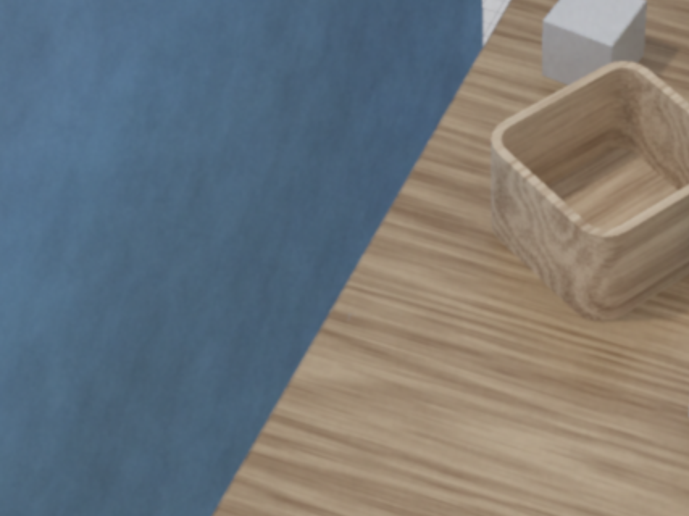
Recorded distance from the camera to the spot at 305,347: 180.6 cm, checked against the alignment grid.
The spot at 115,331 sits 144.7 cm from the camera.
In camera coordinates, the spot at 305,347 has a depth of 180.6 cm.
